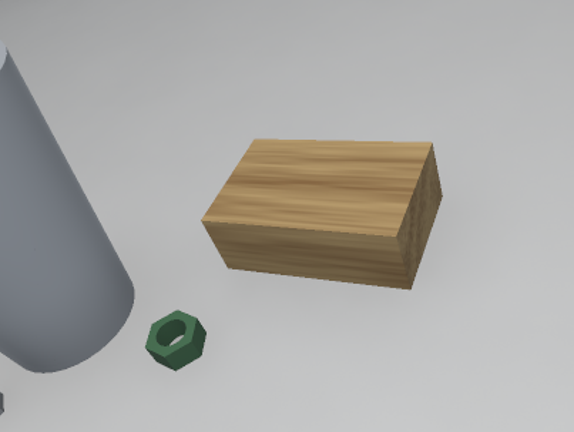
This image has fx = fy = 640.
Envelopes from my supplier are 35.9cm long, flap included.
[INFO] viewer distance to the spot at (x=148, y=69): 45cm
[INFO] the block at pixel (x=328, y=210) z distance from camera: 24.2cm
